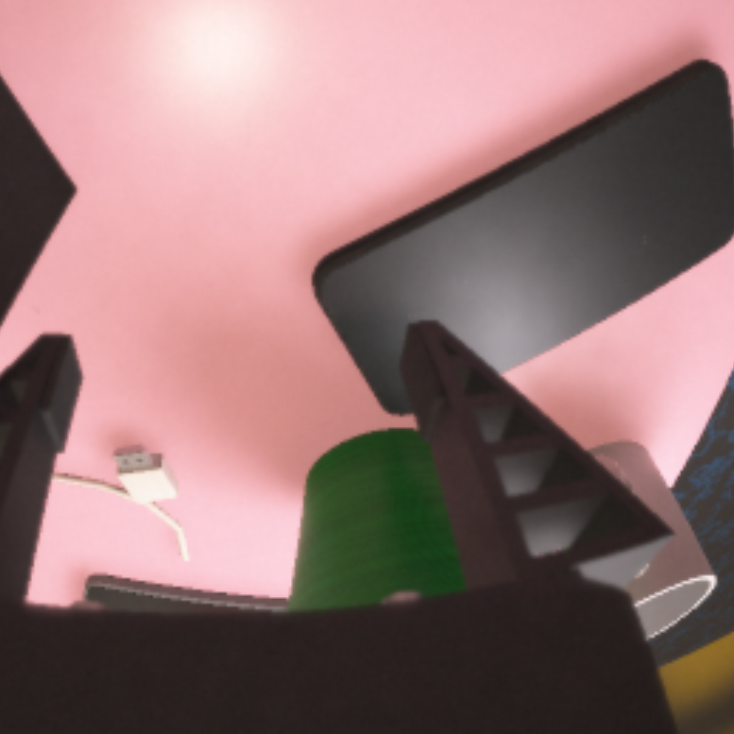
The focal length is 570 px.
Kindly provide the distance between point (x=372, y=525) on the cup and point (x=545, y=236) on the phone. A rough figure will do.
4 inches.

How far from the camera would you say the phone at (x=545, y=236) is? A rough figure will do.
7 inches.

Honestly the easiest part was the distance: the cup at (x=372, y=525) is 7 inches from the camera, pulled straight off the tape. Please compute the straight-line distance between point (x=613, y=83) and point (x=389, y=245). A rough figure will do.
3 inches.

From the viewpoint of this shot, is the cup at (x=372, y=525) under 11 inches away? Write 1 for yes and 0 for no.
1

